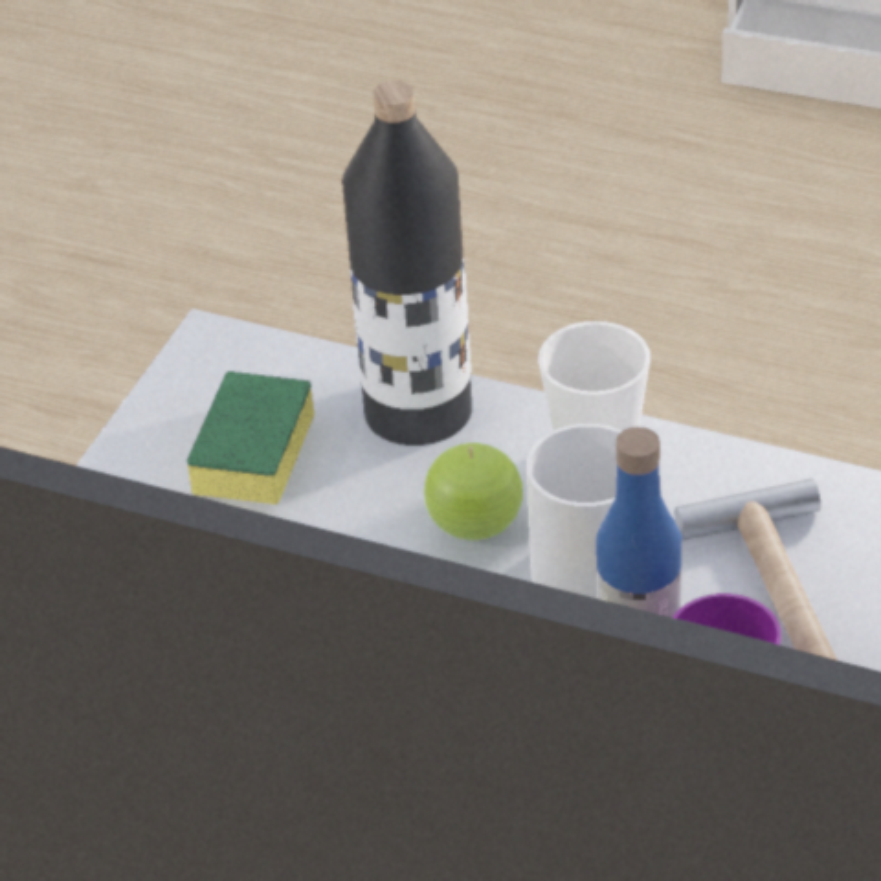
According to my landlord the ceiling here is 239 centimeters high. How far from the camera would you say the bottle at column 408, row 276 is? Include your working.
Real span ≈ 8.7 cm
Edges: (350, 268), (464, 258)
Span in pixels = sqrt((464 - 350)^2 + (268 - 258)^2) = 114 px
Focal length ≈ 2820 px
Distance = focal length * real span / span in pixels = 2820 * 8.7 / 114 = 215.2 cm
